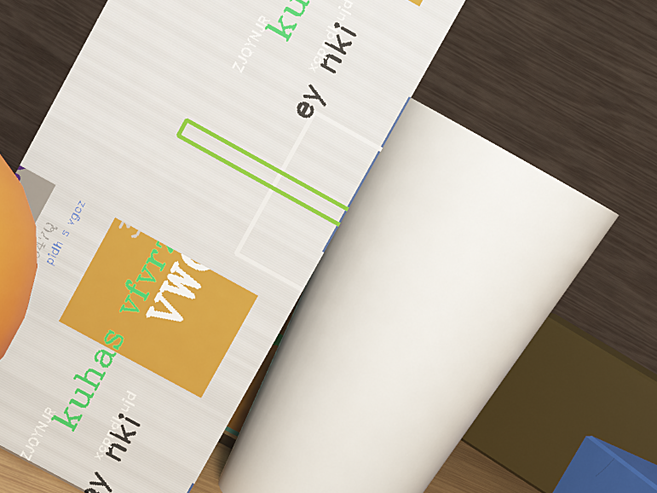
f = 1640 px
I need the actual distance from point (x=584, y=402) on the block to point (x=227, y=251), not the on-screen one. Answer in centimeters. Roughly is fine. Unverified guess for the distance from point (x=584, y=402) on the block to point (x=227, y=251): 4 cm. That's roughly 34 cm.
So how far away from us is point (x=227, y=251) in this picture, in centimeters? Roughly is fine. Estimated at 36 cm.
